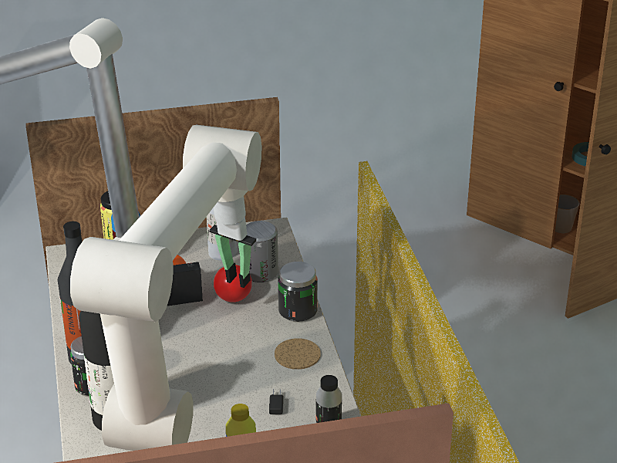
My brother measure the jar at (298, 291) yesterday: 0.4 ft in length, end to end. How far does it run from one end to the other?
0.4 ft end to end.

